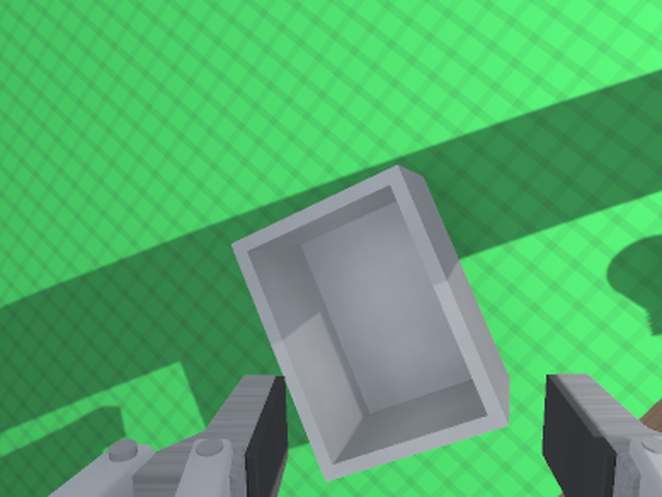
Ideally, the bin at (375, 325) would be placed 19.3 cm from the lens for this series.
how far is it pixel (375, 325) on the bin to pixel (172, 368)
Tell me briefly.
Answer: Looks like 16.8 cm.
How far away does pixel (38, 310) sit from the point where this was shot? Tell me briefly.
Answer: About 45.3 cm from the camera.
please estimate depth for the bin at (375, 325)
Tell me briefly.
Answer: Around 35.1 cm.
